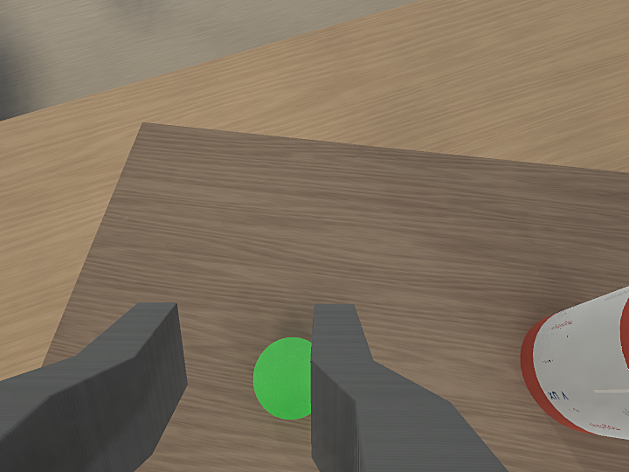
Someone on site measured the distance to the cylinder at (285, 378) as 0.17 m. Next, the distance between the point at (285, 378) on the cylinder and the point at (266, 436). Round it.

0.03 m

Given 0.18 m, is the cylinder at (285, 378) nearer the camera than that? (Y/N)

Y

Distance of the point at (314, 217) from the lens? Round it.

0.22 m

